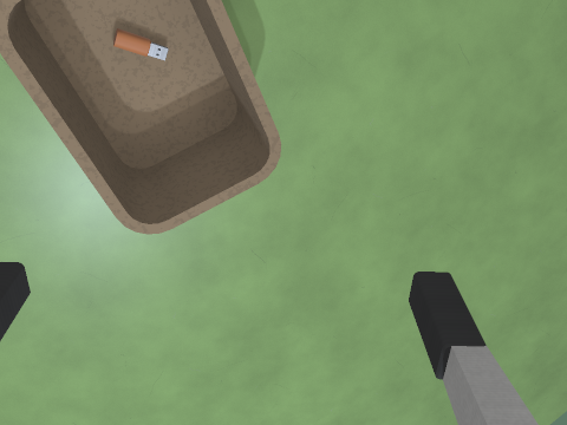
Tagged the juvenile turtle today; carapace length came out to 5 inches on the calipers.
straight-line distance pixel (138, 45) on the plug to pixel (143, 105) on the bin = 2 inches.
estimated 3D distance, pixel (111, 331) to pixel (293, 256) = 7 inches.
